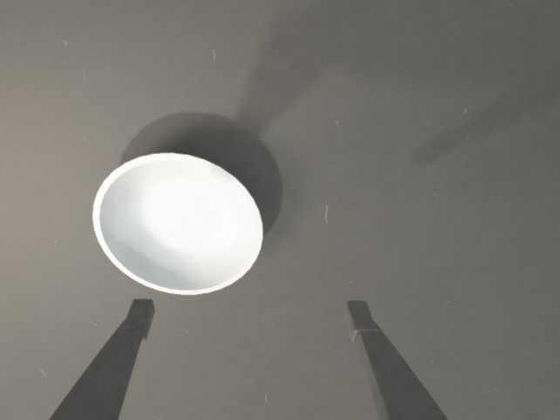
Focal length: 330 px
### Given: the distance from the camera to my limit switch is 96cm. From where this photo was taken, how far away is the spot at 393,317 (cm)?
24

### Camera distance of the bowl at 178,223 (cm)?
19

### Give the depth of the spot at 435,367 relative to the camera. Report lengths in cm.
27

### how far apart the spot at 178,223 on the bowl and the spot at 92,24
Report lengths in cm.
10

